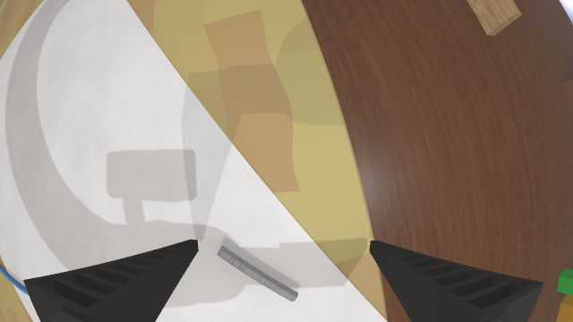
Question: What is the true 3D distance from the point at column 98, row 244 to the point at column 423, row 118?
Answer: Approximately 39.3 inches

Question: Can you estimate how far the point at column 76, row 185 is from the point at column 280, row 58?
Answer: Approximately 7.1 inches

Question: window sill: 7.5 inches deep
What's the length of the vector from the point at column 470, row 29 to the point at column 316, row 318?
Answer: Approximately 58.7 inches

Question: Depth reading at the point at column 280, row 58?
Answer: Approximately 5.8 inches

